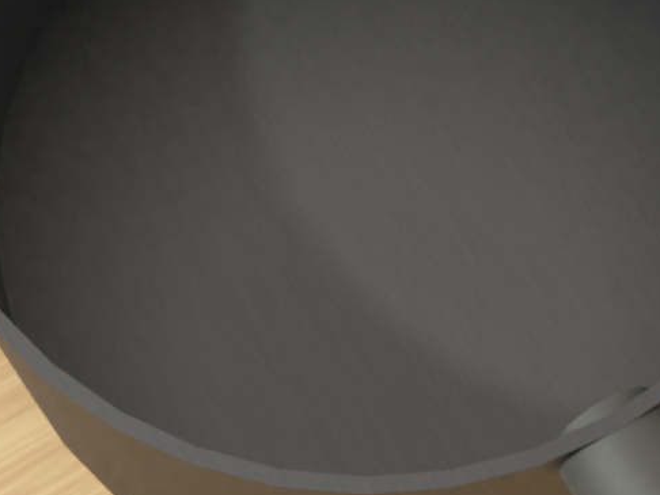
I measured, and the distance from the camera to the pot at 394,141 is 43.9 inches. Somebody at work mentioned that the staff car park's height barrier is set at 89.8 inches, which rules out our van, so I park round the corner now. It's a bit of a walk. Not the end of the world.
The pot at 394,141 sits 43.9 inches from the camera.
